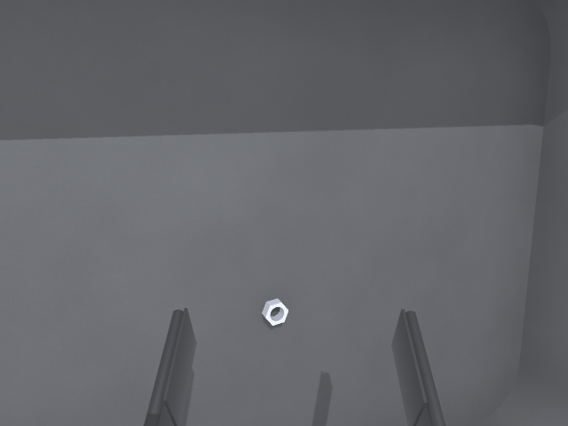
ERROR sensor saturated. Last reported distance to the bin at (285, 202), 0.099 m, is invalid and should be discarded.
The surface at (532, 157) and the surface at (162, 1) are 0.205 m apart.
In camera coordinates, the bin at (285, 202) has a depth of 0.181 m.
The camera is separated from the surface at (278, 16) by 0.165 m.
